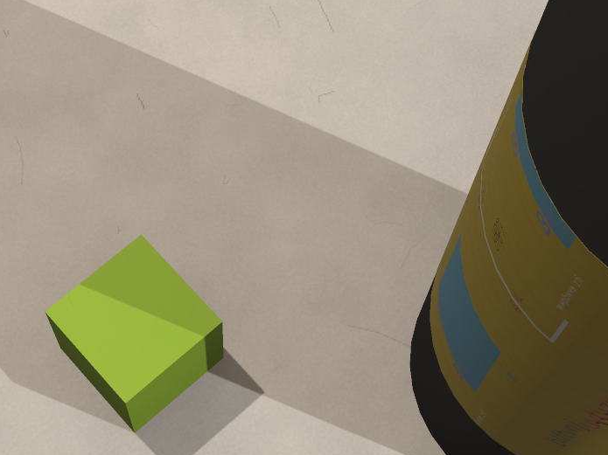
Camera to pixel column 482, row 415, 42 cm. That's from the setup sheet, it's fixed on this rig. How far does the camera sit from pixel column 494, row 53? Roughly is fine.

55 cm

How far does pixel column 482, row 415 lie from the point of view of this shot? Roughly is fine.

42 cm

